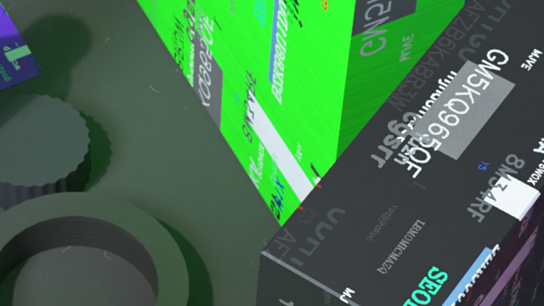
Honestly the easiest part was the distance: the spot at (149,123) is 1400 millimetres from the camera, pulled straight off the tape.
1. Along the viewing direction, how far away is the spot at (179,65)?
The camera is 1428 millimetres from the spot at (179,65).
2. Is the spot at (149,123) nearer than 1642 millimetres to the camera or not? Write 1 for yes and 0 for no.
1
